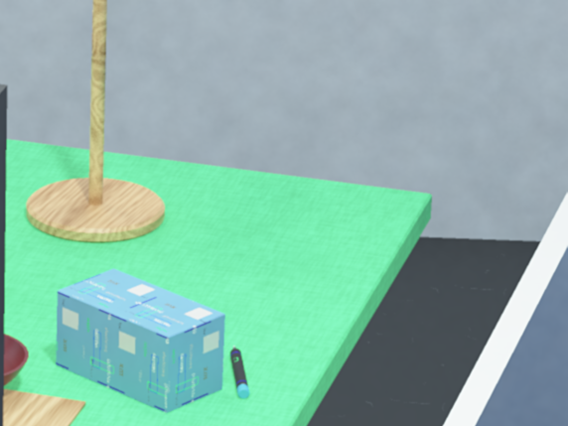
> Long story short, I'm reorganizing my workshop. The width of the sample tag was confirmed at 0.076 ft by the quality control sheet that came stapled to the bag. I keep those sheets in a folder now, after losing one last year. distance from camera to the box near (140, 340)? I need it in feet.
11
